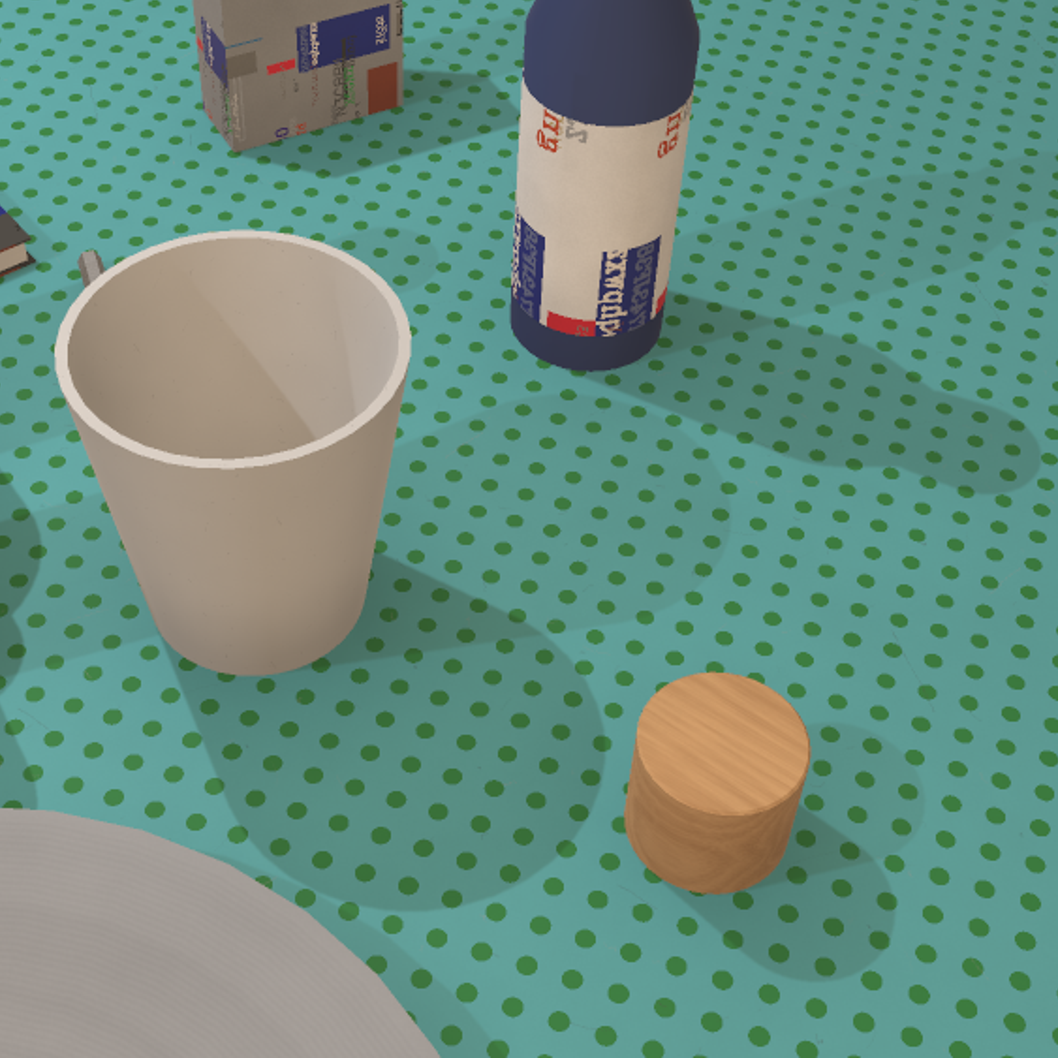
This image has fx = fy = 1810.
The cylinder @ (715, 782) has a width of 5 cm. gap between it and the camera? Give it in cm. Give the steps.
True size = 5.0 cm, as given
Edges: (631, 766), (799, 800)
Size in pixels = sqrt((799 - 631)^2 + (800 - 766)^2) = 171 px
Distance from the camera = focal length * true size / size in pixels = 1810 * 5.0 / 171 = 52.9 cm
